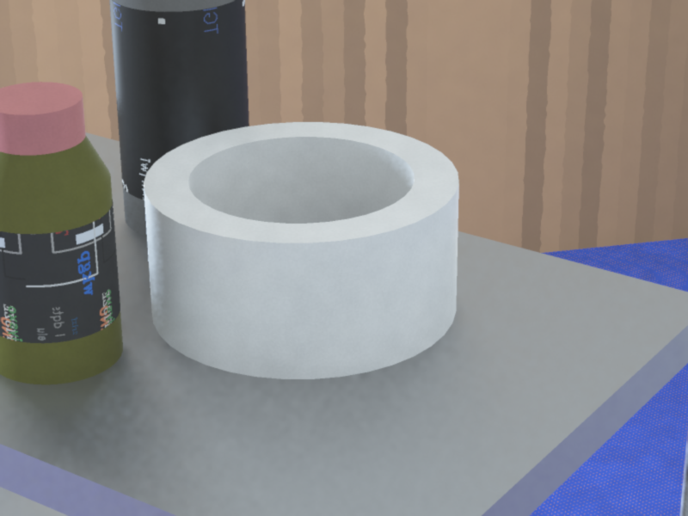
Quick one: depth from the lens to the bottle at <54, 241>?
about 519 millimetres
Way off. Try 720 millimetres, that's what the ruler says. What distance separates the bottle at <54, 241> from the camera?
720 millimetres
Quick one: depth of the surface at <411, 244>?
about 744 millimetres
